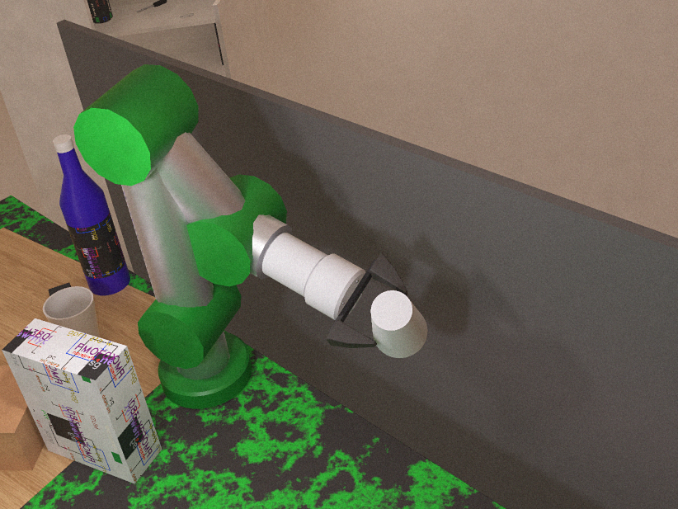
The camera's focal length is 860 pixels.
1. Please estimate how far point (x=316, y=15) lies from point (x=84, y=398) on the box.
3843 mm
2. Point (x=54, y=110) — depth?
2652 mm
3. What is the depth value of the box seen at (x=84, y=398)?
1104 mm
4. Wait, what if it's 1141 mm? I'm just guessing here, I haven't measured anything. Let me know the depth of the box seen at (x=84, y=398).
1104 mm
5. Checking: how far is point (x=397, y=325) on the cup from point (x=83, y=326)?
585 mm
